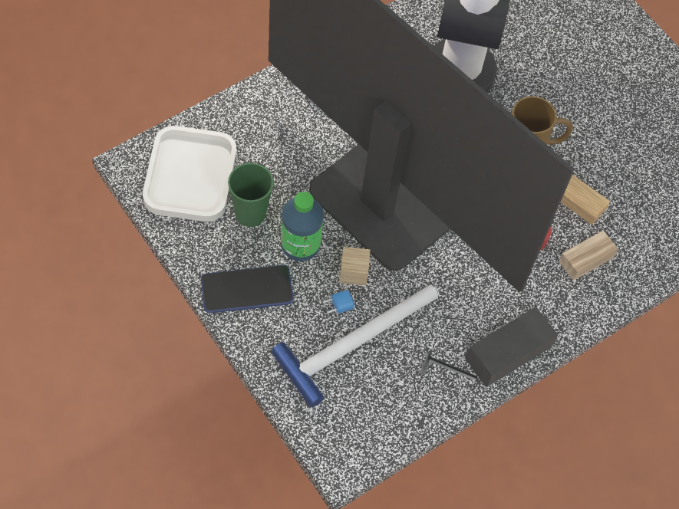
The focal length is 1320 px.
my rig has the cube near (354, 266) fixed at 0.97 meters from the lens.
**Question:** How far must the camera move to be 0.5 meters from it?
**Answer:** 0.47 meters

